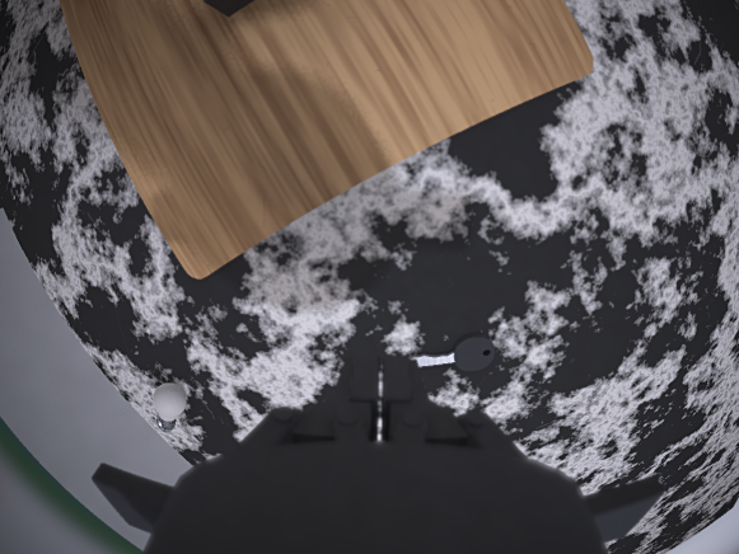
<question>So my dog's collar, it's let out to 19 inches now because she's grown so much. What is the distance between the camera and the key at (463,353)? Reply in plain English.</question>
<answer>The key at (463,353) sits about 6.7 inches away.</answer>
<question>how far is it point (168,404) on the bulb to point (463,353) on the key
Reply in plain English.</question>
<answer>The distance is about 6.9 inches.</answer>
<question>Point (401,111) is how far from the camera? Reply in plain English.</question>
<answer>Point (401,111) sits about 5.1 inches away.</answer>
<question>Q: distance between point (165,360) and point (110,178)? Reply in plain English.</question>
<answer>Roughly 4.5 inches.</answer>
